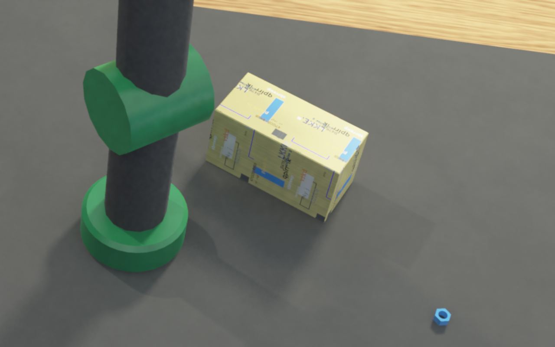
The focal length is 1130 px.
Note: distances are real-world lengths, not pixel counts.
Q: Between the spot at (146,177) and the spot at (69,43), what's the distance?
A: 29.3 cm
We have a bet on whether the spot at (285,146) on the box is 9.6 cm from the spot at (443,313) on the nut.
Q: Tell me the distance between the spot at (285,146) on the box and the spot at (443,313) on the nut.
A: 20.2 cm
